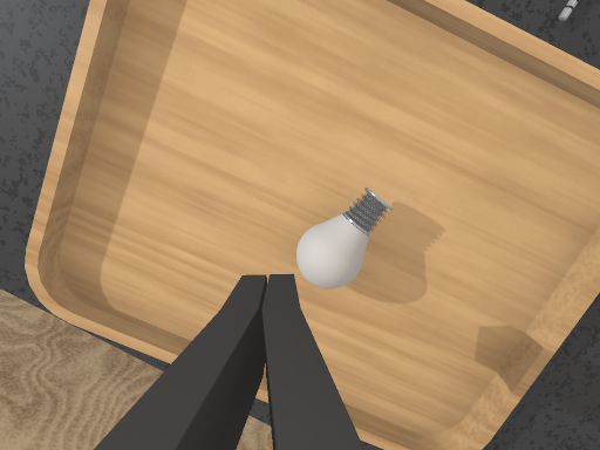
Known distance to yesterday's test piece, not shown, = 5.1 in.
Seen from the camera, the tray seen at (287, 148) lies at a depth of 6.7 in.
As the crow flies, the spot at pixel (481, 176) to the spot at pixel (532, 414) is 6.1 in.
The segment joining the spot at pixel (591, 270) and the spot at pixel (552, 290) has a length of 0.8 in.
